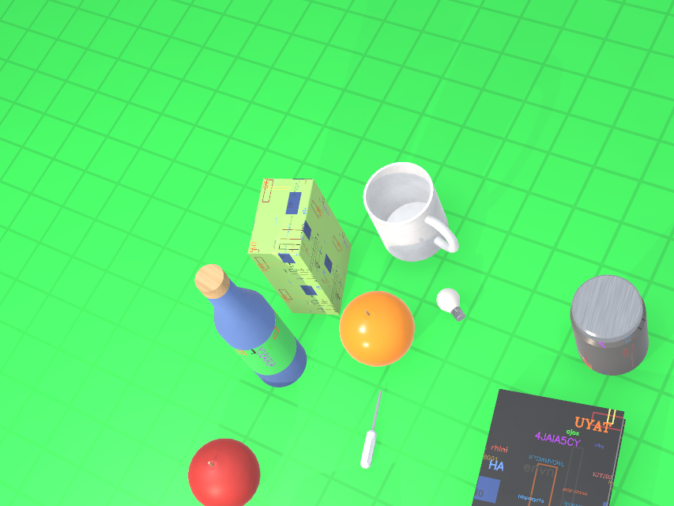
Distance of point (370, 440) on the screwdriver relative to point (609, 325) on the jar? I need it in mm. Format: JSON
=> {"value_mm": 288}
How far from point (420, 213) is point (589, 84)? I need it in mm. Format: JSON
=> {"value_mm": 289}
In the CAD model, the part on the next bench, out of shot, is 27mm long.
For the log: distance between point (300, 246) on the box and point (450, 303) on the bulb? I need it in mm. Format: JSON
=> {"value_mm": 191}
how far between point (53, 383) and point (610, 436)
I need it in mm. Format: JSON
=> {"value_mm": 658}
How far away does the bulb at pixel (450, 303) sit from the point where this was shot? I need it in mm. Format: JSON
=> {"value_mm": 1280}
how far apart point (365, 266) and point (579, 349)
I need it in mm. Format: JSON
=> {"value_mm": 279}
